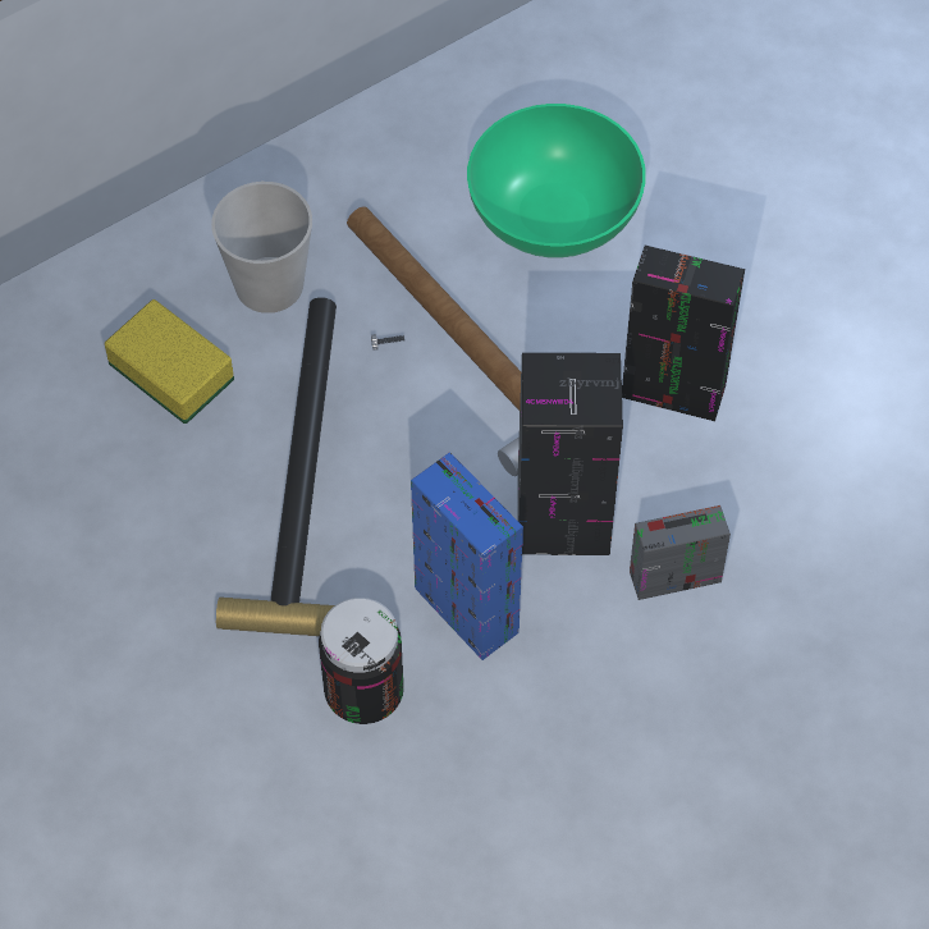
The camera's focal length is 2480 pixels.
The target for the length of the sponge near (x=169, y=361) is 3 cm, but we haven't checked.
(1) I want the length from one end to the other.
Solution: around 10 cm
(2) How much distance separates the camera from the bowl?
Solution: around 232 cm
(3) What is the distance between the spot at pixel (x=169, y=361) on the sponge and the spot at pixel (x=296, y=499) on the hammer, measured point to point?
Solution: around 18 cm
